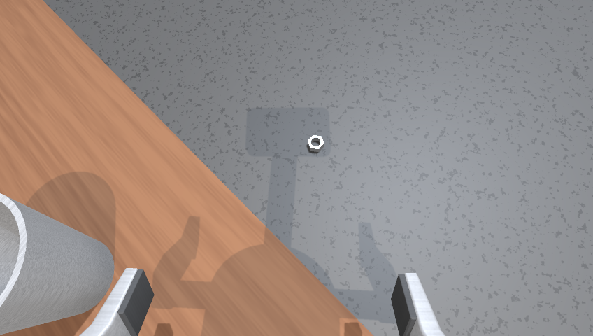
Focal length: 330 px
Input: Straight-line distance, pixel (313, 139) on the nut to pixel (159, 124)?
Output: 11.4 centimetres
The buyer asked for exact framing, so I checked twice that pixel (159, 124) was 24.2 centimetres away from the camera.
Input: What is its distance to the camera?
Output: 24.2 centimetres
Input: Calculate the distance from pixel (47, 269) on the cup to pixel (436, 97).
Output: 24.3 centimetres
